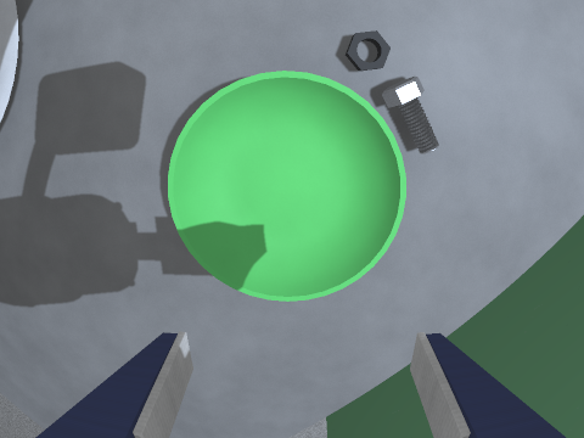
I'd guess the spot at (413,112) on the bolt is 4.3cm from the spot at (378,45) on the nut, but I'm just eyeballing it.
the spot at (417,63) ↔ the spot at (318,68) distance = 5.3cm
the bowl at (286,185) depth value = 19.6cm
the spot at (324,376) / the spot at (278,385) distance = 3.5cm
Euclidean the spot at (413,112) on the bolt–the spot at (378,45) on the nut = 3.8cm
